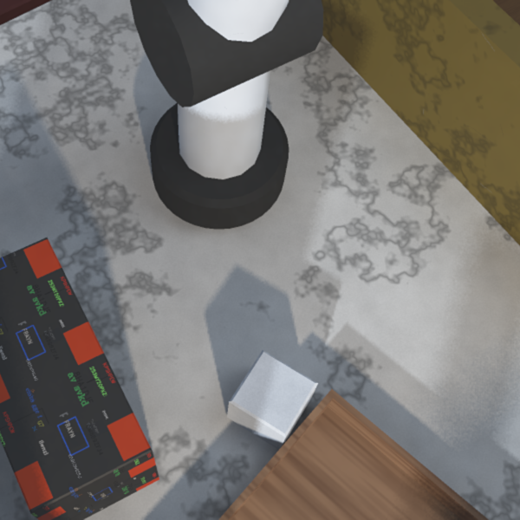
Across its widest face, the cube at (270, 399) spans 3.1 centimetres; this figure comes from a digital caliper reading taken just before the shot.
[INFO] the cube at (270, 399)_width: 3.1 centimetres
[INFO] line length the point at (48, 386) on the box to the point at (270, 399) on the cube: 10.3 centimetres
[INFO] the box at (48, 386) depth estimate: 33.3 centimetres
